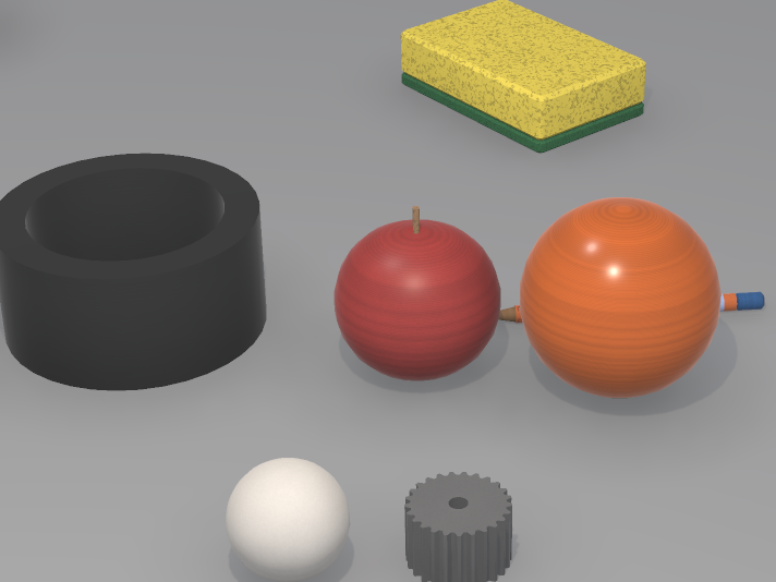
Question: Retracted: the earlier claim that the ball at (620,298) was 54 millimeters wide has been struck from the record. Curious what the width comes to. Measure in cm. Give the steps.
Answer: Depth ≈ 69.1 cm
Endpoints: (520, 298), (720, 298)
Size in the image = 720 − 520 = 200 px
Focal length ≈ 1930 px
True size = depth × size in the image ÷ focal length = 69.1 × 200 ÷ 1930 = 7.2 cm
